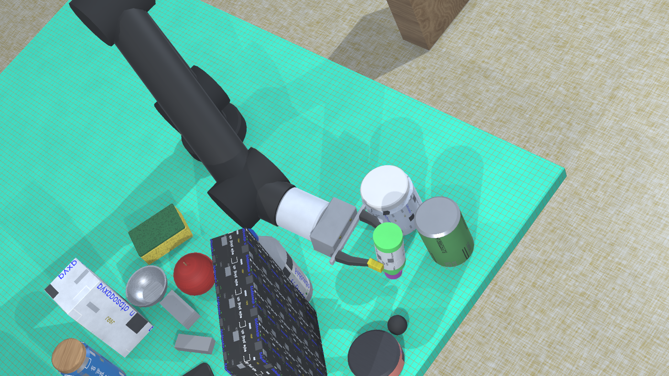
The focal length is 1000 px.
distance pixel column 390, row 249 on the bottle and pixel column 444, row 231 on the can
0.1 meters
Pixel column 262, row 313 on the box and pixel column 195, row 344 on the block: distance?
0.37 meters
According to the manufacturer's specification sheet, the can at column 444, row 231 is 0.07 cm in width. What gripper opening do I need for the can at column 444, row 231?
That 0.07 cm doesn't fit this picture. I'd estimate 0.07 meters.
